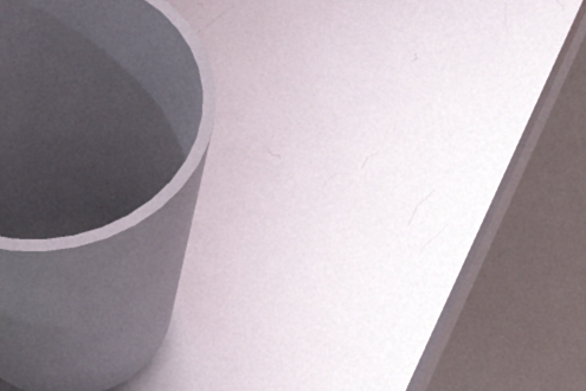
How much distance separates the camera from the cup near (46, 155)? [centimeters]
51.3cm
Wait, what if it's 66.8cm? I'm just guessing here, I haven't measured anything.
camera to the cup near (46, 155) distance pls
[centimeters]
51.3cm
